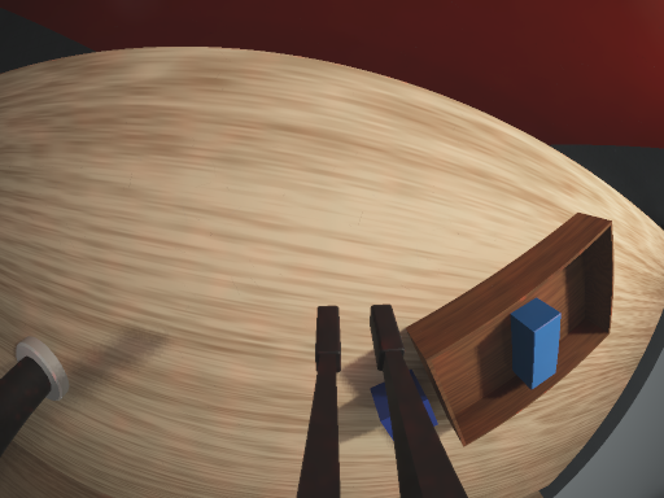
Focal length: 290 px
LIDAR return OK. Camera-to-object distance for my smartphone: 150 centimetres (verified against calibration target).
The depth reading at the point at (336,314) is 11.4 centimetres.
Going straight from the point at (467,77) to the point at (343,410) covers 71.9 centimetres.
